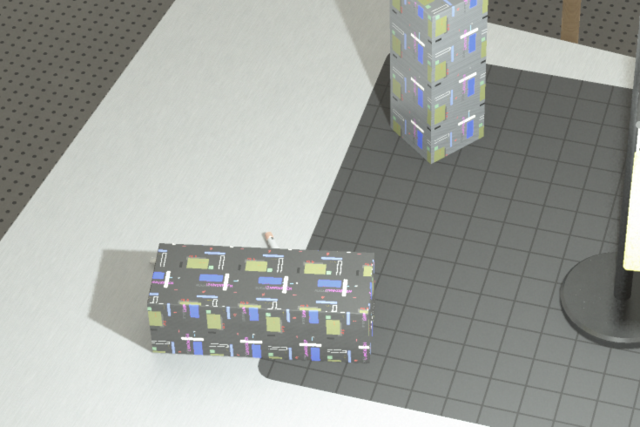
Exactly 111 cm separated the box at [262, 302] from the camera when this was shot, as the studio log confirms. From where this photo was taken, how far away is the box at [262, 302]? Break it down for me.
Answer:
Distance = 111.0 cm (from the question)
There's nothing to calculate: the depth is 111.0 cm.
